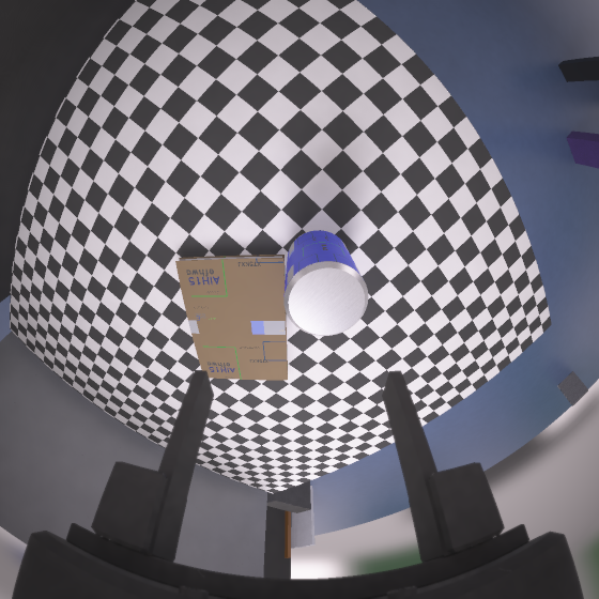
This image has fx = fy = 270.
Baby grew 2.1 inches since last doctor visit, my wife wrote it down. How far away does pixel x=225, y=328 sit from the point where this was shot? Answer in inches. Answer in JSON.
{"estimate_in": 14.1}
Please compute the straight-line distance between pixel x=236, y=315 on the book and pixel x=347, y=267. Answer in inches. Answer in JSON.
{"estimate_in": 7.3}
